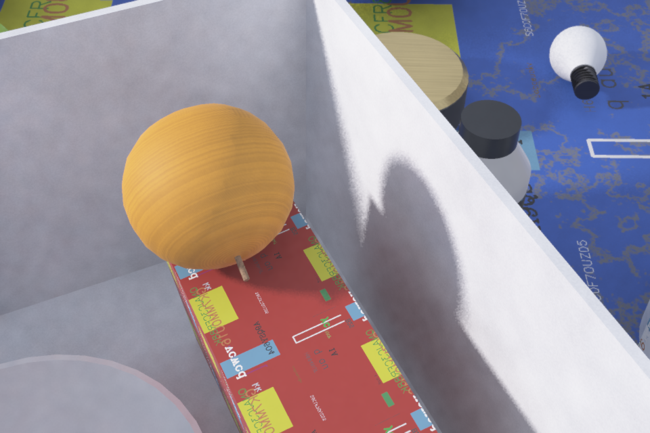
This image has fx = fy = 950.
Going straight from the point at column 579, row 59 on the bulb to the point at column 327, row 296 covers 32.4 cm.
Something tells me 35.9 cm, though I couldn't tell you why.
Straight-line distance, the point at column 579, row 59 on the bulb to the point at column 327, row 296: 32.4 cm.
